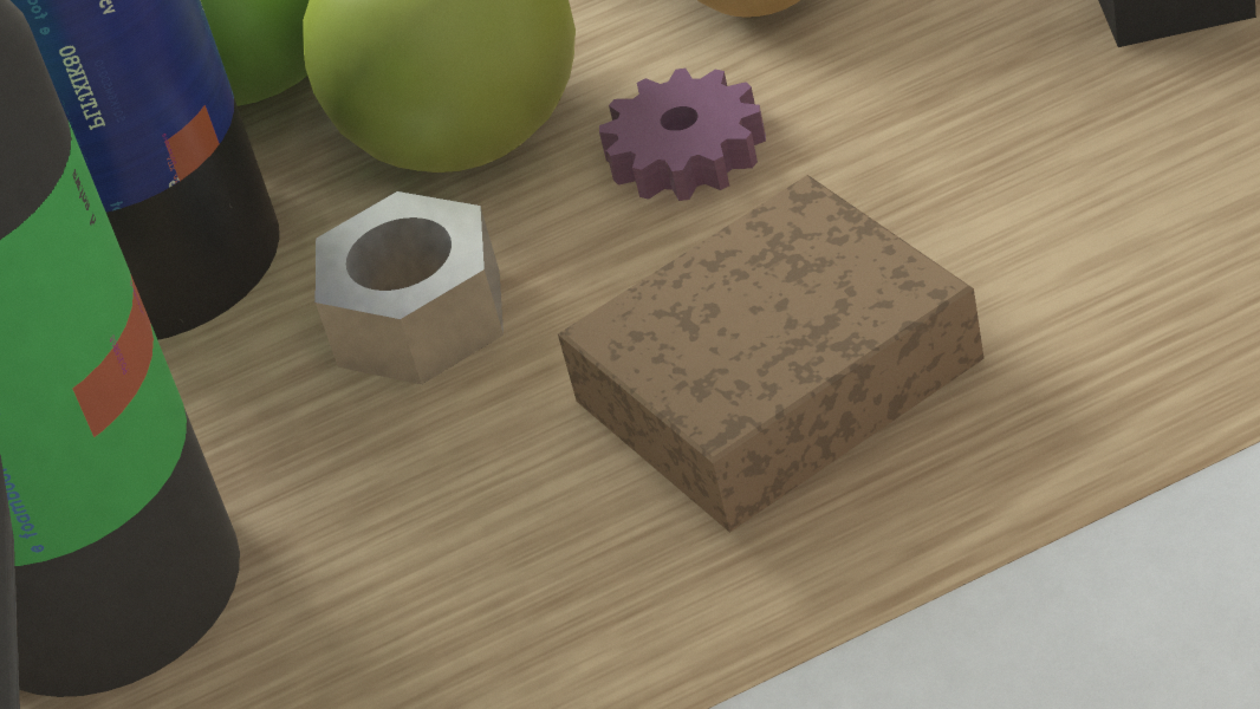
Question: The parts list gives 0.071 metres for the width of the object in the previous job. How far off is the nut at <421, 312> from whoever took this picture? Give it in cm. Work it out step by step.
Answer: Real span ≈ 4.1 cm
Opposite edges: (320, 313), (497, 262)
Span in the image = √((497 - 320)² + (313 - 262)²) = 184 px
Focal length ≈ 2810 px
Depth = focal length · real span / span in the image = 2810 · 4.1 / 184 = 62.6 cm
